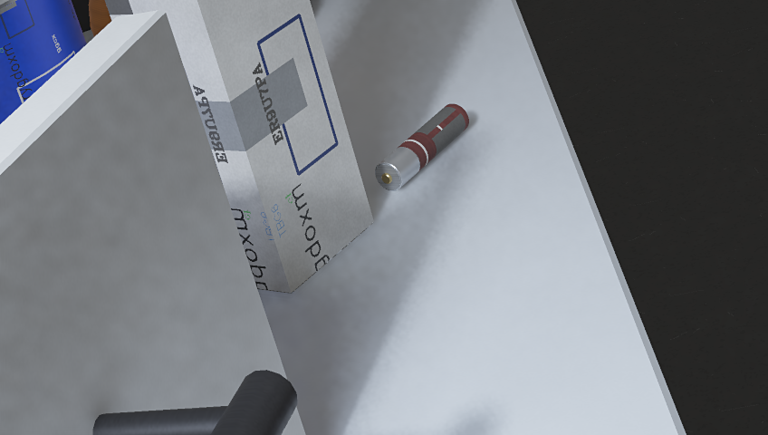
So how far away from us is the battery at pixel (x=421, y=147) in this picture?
approximately 53.4 centimeters

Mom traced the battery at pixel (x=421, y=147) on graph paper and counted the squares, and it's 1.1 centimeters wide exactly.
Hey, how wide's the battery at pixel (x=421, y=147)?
1.1 centimeters

